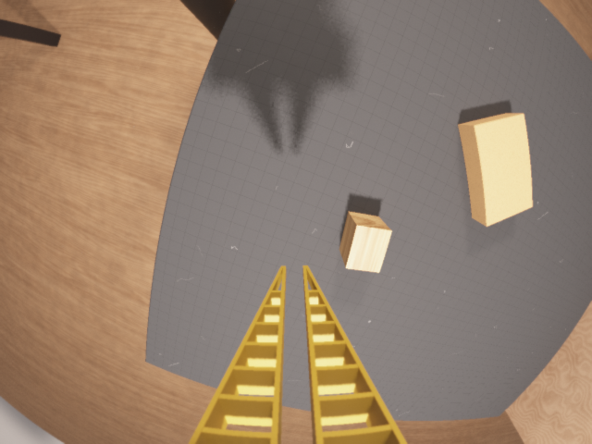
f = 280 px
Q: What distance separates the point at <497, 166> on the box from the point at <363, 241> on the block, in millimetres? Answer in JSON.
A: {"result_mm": 152}
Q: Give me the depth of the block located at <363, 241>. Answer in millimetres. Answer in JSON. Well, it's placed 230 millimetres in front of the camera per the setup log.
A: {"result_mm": 230}
